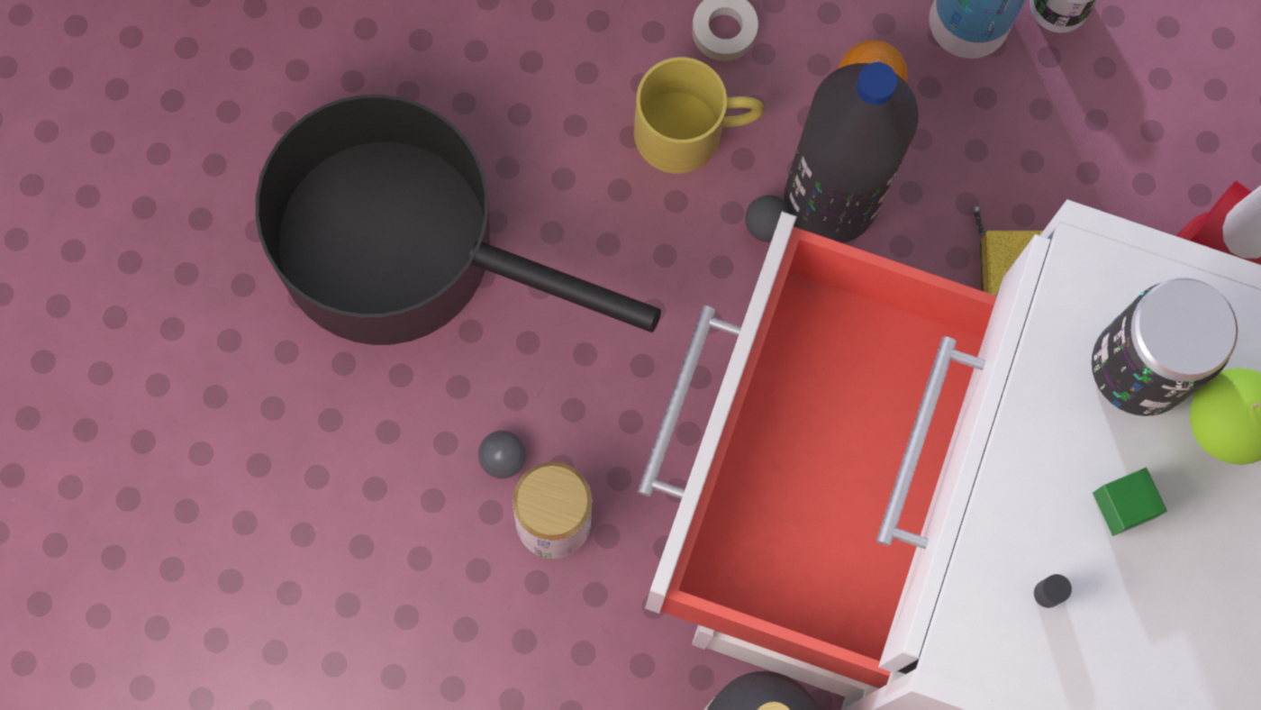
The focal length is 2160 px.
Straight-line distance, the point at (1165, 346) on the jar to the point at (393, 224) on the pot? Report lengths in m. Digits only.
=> 0.81
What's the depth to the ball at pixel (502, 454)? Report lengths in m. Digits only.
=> 1.88
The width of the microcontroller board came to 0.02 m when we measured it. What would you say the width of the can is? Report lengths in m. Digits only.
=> 0.06
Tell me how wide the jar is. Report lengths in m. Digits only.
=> 0.07
